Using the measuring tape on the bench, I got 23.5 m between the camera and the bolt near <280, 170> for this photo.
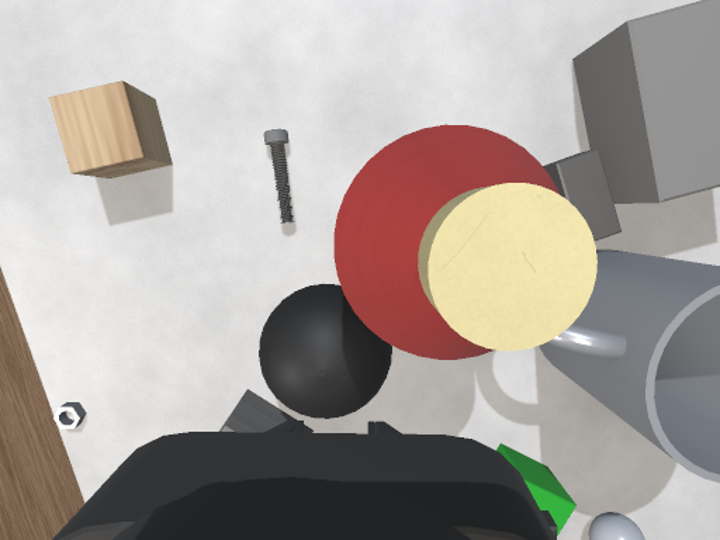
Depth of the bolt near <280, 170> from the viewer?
I think there's been a mix-up: it looks like 23.5 centimetres, not 23.5 m.
